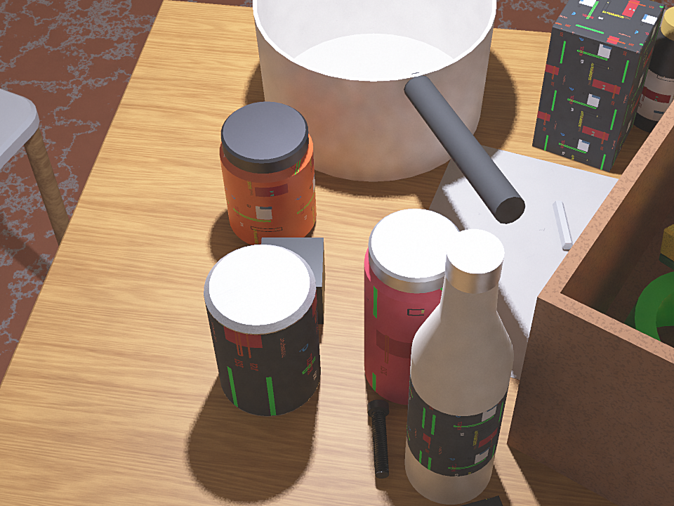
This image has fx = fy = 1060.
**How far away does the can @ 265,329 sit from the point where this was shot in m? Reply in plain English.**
It's 0.675 meters away.

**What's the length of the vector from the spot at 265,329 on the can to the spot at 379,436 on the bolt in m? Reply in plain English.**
The distance is about 0.123 meters.

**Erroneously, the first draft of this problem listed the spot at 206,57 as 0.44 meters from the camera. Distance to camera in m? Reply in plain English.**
I'd estimate 1.009 meters.

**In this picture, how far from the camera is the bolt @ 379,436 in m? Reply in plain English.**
It's roughly 0.733 meters from the lens.

